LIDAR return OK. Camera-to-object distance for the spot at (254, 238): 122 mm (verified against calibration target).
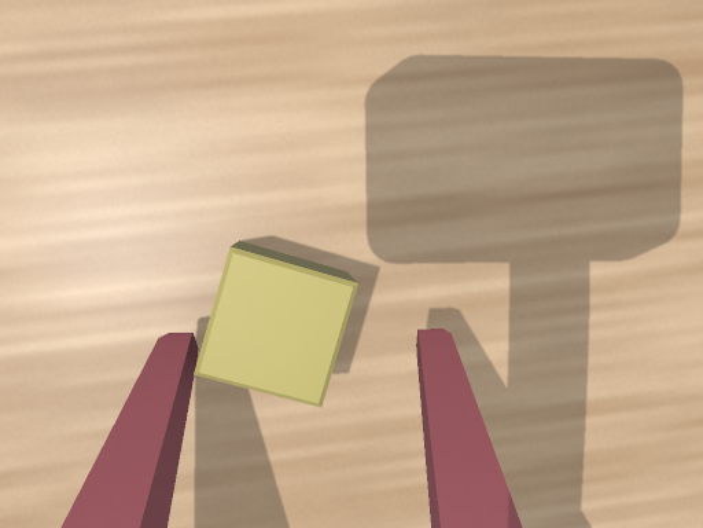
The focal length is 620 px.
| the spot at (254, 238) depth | 122 mm |
